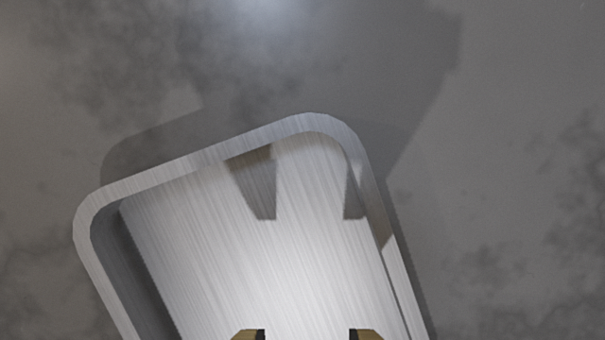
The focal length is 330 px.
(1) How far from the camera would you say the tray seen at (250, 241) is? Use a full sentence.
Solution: The camera is separated from the tray seen at (250, 241) by 13.9 cm.
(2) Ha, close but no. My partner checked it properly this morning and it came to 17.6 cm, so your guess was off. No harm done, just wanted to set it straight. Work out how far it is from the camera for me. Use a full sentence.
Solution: Relative to the camera, the tray seen at (250, 241) sits at a depth of 17.6 cm.
